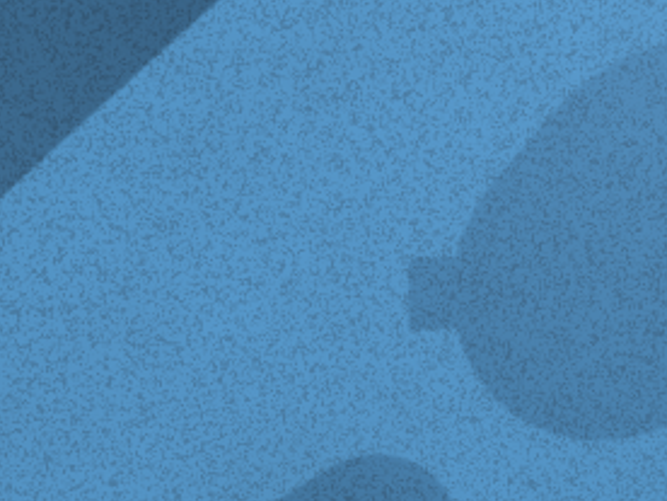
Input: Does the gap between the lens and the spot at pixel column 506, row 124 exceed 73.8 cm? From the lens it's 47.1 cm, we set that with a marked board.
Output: No.
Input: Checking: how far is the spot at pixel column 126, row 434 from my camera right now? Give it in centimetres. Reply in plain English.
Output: In camera coordinates, the spot at pixel column 126, row 434 has a depth of 43.7 cm.
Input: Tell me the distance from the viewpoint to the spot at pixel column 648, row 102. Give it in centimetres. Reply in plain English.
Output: Along the camera's viewing axis, the spot at pixel column 648, row 102 is 47.9 cm out.
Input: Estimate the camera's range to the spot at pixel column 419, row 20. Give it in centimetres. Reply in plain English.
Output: Relative to the camera, the spot at pixel column 419, row 20 sits at a depth of 47.3 cm.
